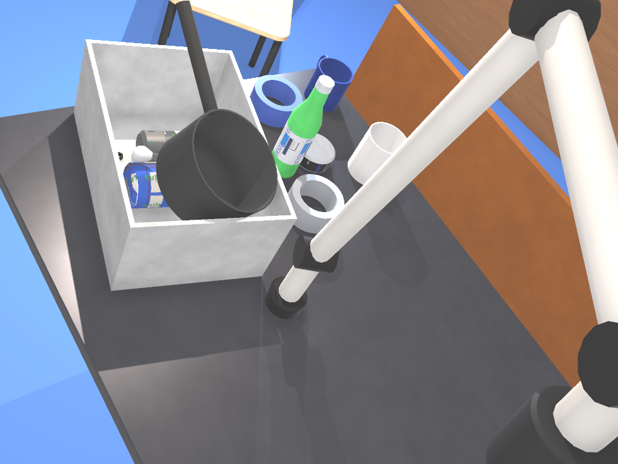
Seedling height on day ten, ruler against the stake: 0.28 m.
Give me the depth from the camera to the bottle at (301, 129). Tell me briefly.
Approximately 1.22 m.

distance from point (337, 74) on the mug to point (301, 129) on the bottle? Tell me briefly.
roughly 0.34 m

